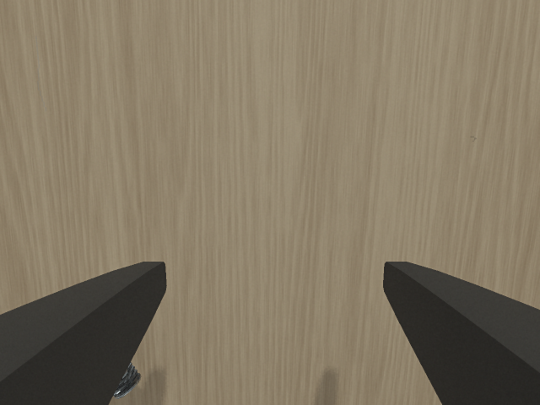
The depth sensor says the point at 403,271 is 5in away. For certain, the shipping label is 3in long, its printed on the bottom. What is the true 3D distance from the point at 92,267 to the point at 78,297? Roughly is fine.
Approx. 4in
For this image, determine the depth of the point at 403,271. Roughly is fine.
5in
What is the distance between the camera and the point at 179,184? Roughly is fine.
Approx. 8in
